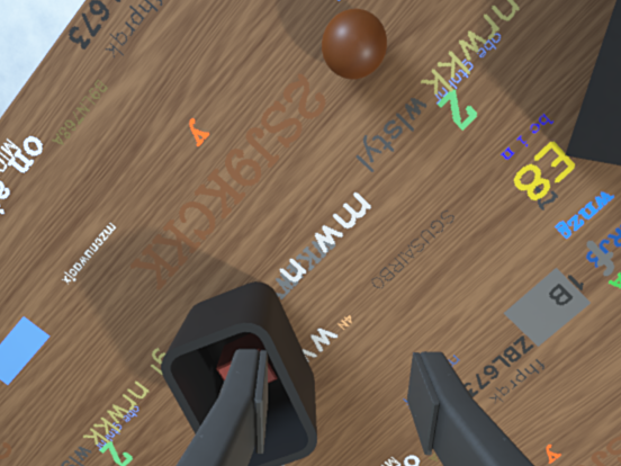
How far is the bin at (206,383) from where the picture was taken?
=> 32.8 centimeters
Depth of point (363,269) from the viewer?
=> 34.2 centimeters
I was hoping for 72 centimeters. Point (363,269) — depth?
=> 34.2 centimeters
